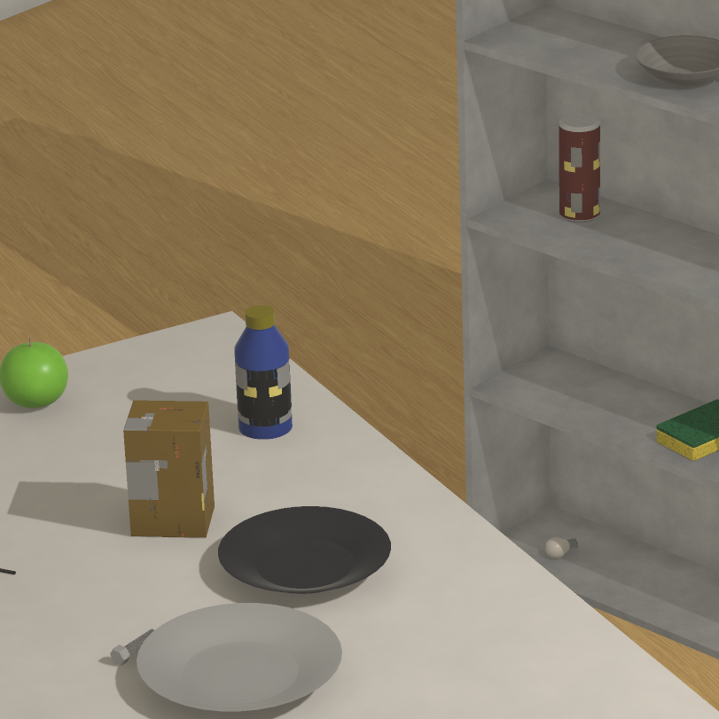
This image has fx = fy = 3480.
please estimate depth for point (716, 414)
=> approx. 4.5 m
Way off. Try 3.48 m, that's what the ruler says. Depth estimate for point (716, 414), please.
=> 3.48 m
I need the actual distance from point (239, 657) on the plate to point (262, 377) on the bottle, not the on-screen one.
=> approx. 0.34 m
